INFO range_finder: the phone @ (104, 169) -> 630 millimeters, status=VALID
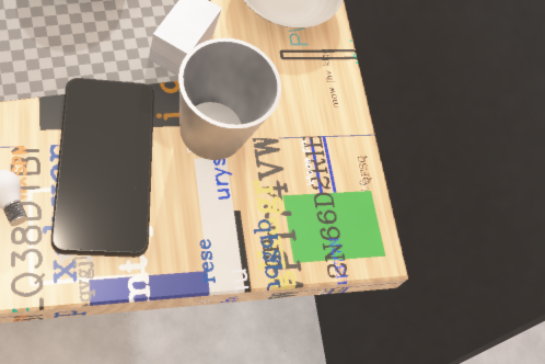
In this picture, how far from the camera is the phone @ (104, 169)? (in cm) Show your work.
Depth = 63.0 cm (as stated)
No estimate is needed, so the answer is 63.0 cm.
